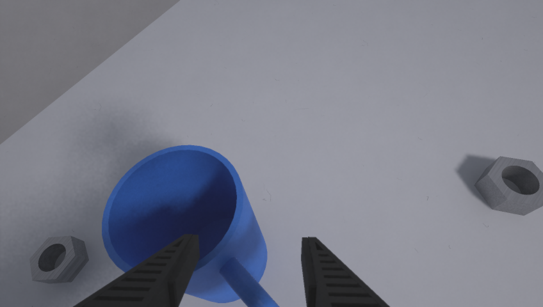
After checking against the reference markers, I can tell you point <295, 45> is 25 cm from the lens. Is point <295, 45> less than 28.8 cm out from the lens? yes
